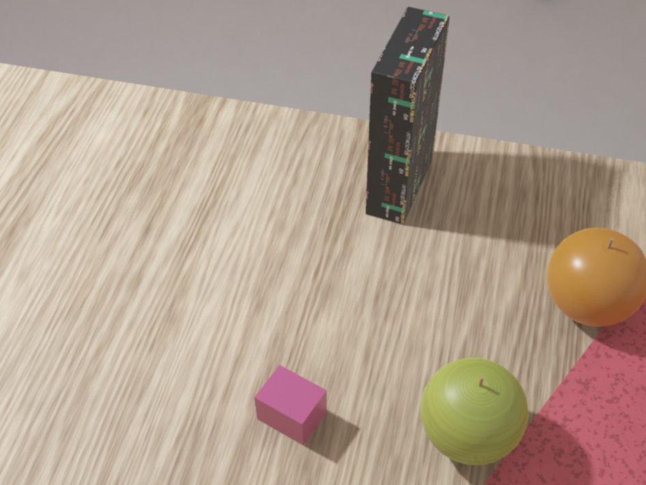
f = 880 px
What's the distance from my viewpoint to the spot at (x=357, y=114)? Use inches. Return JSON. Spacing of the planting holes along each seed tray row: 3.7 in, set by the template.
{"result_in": 87.9}
